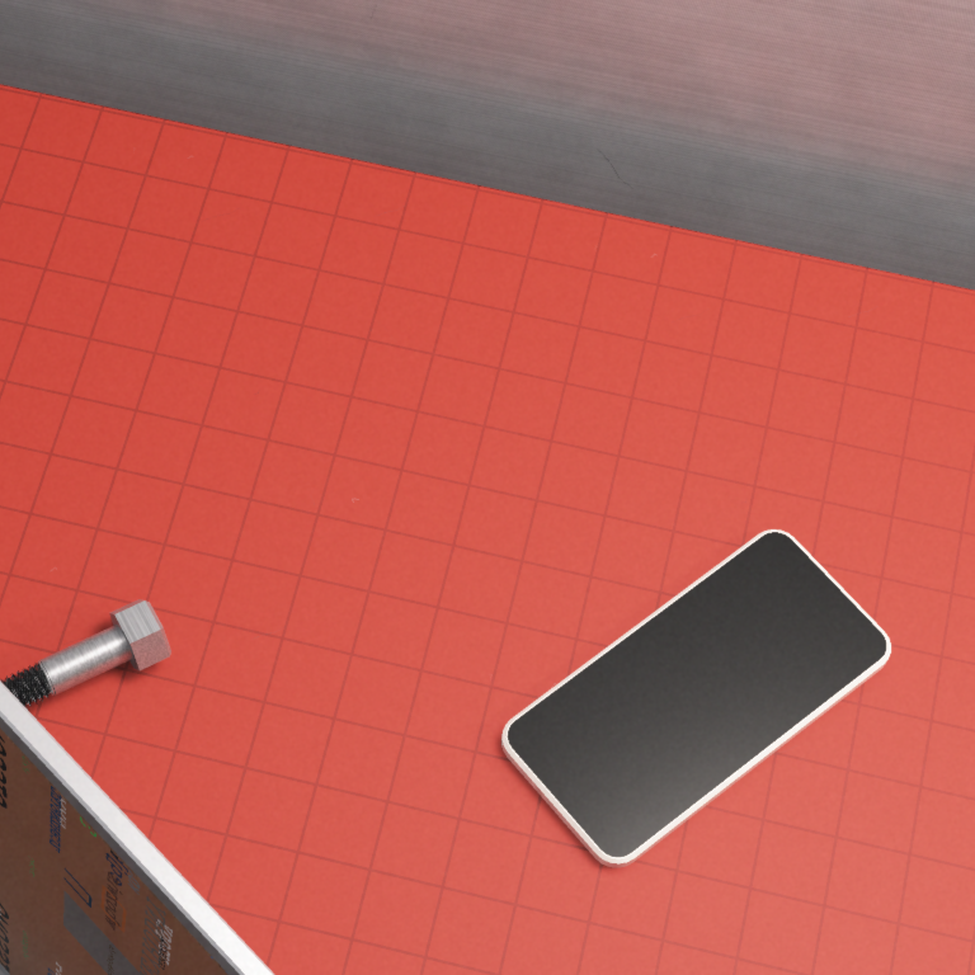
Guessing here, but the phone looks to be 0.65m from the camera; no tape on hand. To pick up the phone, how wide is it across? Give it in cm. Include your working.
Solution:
Depth ≈ 107.5 cm
Endpoints: (640, 623), (753, 768)
Size in pixels = √((753 - 640)² + (768 - 623)²) = 184 px
Focal length ≈ 2670 px
Real size = depth × size in pixels / focal length = 107.5 × 184 / 2670 = 7.4 cm
